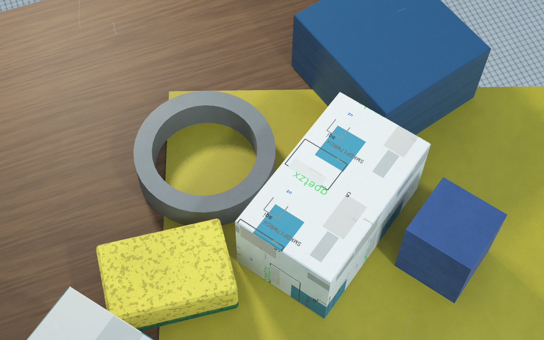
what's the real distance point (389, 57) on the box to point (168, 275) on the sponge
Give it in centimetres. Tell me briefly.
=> About 21.9 cm.
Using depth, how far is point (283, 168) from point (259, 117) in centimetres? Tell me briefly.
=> Somewhere around 7.9 cm.
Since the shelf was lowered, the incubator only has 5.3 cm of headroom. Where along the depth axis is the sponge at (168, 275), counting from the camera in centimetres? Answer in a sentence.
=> I'd say 59.4 cm.
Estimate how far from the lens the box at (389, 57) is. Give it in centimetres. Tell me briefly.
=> Looks like 64.4 cm.
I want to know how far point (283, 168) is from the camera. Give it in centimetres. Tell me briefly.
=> Depth: 59.7 cm.
